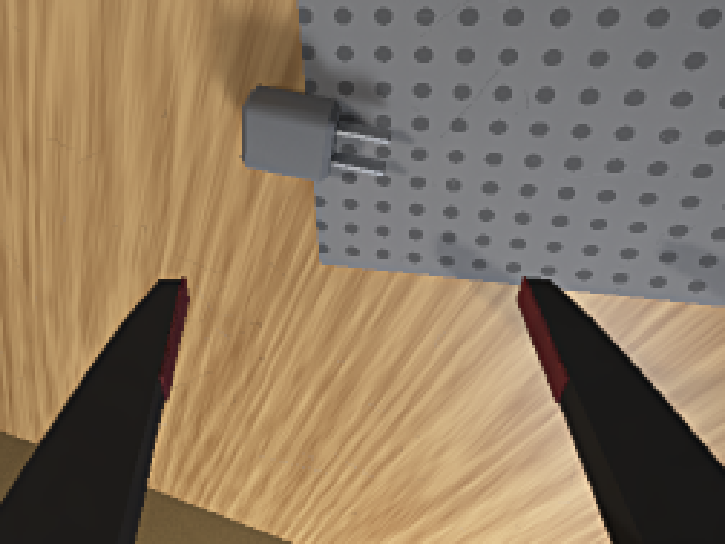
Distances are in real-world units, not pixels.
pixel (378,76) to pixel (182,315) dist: 3.9 inches
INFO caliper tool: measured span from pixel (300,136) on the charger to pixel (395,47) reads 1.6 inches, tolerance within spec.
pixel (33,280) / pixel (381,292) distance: 7.2 inches
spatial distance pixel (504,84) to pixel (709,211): 3.2 inches
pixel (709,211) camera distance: 8.1 inches
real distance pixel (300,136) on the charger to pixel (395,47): 1.6 inches
